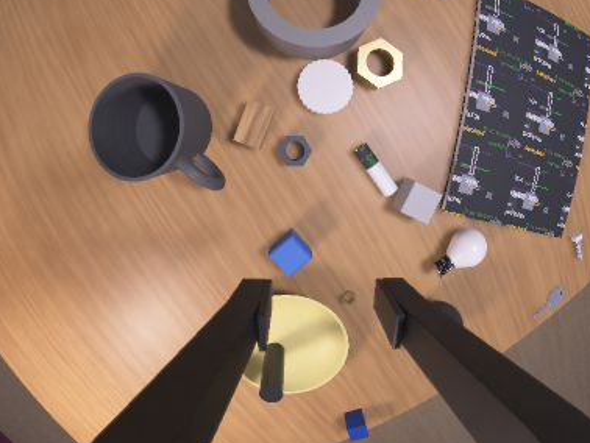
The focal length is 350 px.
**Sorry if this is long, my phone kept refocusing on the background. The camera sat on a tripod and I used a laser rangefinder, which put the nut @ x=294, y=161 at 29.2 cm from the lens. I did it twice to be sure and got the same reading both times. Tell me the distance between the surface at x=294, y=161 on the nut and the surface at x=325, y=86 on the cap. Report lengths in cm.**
~6.9 cm

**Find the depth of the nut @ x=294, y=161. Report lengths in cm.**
29.2 cm

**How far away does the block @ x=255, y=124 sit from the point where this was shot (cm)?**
~27.6 cm

